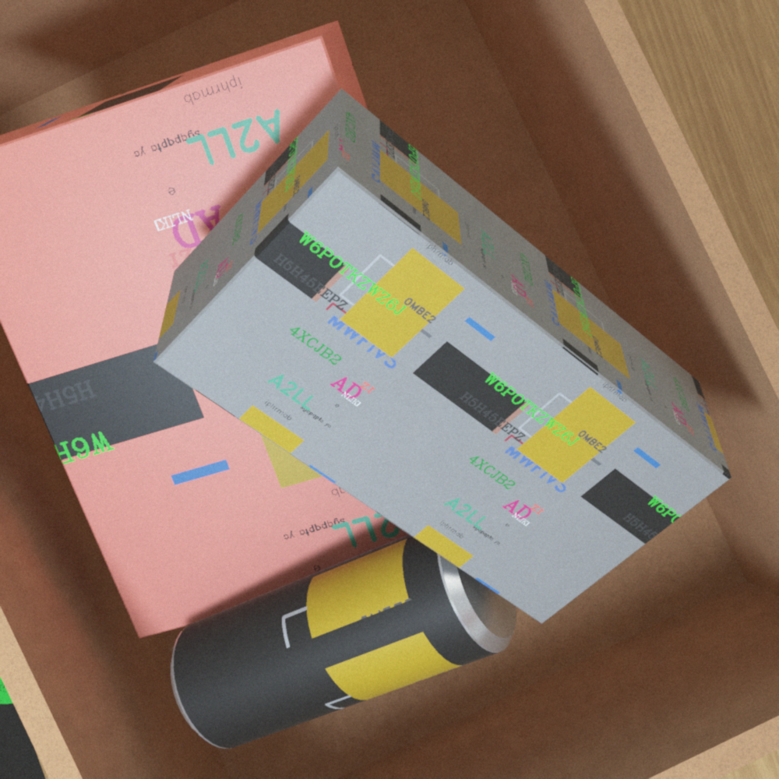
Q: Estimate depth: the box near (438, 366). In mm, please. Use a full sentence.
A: In camera coordinates, the box near (438, 366) has a depth of 447 mm.
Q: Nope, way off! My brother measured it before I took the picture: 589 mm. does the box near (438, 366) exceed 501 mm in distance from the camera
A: yes
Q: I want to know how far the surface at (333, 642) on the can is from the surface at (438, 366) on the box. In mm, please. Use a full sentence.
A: A straight line from the surface at (333, 642) on the can to the surface at (438, 366) on the box would be 170 mm long.
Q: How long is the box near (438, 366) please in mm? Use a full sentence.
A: Along its longest axis, the box near (438, 366) measures 244 mm.
